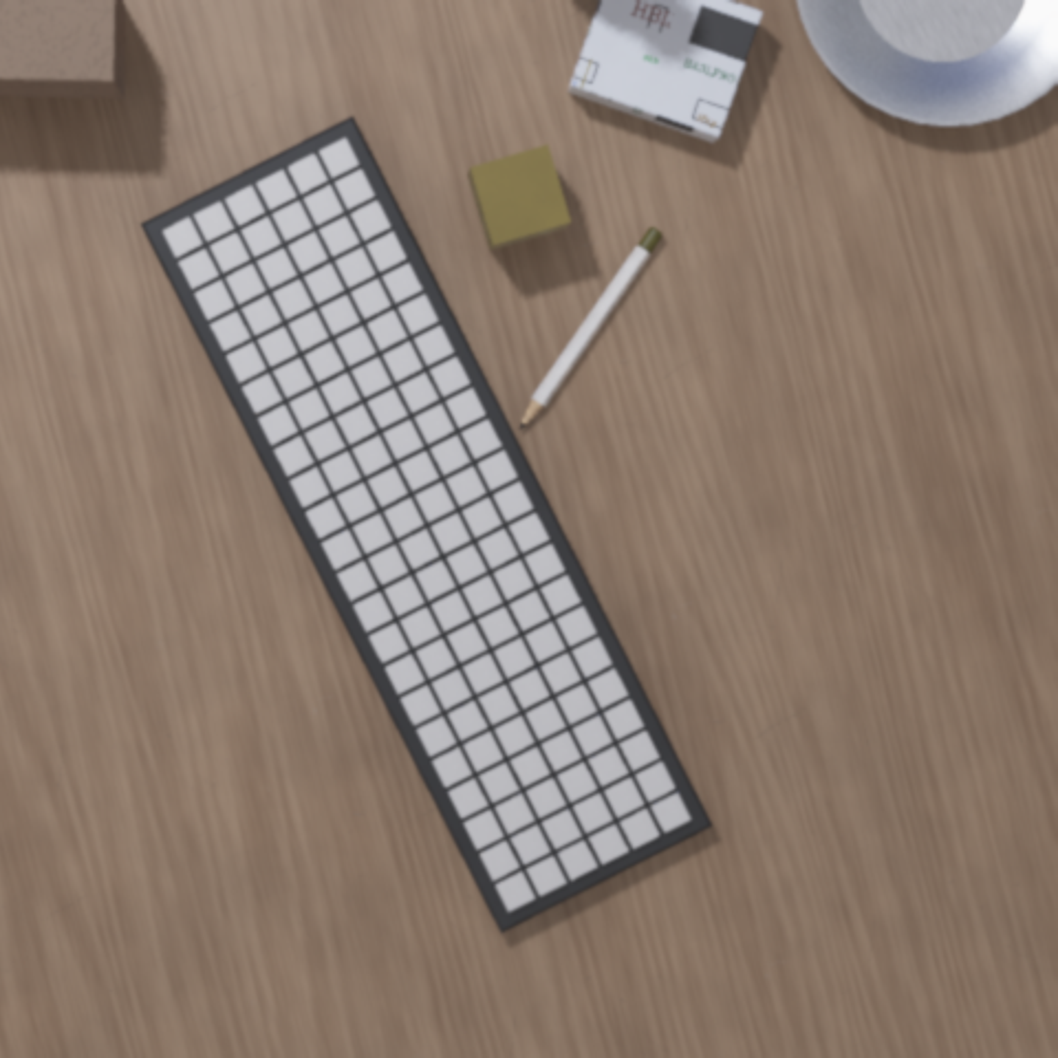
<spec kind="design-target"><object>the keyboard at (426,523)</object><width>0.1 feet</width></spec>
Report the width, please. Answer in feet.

0.4

